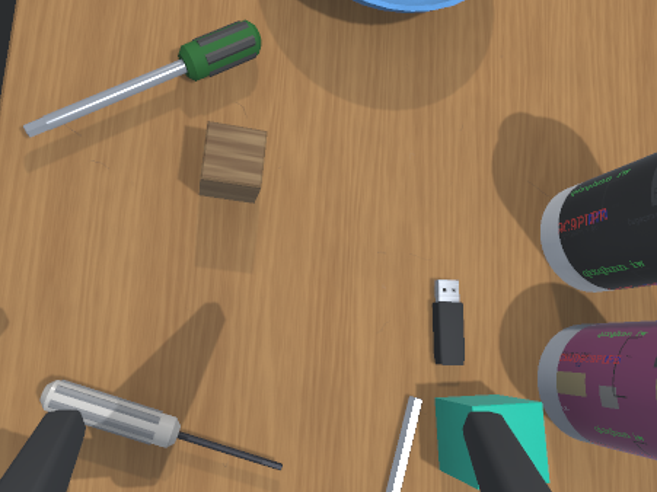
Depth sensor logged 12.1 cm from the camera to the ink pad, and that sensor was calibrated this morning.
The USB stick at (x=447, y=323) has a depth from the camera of 26.9 cm.
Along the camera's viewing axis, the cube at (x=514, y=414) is 23.8 cm out.
